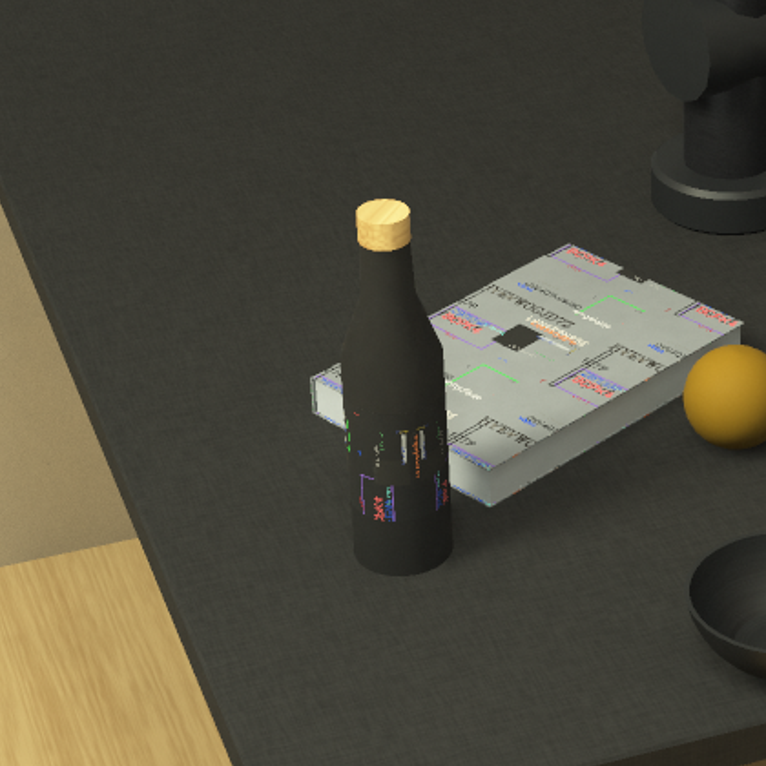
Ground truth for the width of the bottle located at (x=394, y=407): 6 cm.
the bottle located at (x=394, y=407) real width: 6 cm
